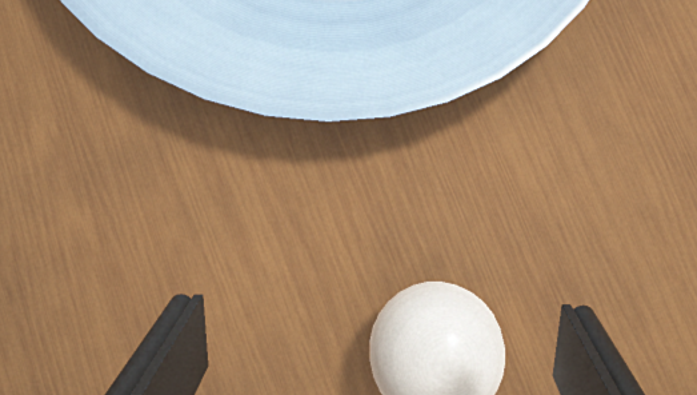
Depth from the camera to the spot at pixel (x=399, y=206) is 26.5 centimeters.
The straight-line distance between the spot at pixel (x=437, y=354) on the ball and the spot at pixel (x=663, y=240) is 13.8 centimeters.
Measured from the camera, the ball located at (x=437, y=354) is 20.7 centimeters away.
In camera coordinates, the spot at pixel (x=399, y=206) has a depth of 26.5 centimeters.
